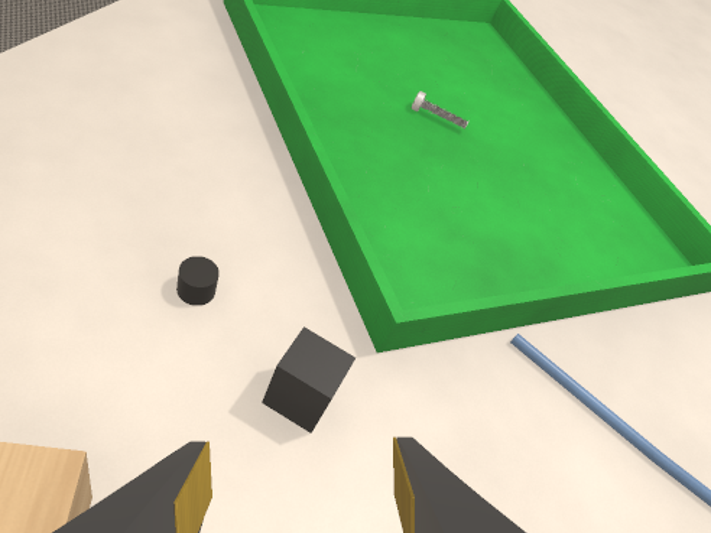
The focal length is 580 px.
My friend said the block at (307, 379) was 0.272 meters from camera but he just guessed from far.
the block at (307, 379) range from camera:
0.193 meters
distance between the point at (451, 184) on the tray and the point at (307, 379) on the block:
0.172 meters
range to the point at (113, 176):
0.261 meters
